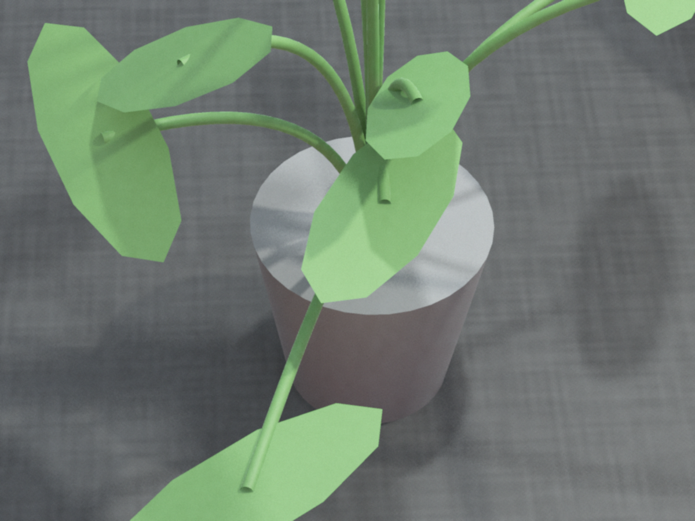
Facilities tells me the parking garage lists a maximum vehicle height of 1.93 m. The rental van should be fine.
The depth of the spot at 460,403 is 0.824 m.
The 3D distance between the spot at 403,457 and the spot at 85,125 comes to 0.192 m.
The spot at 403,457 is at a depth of 0.807 m.
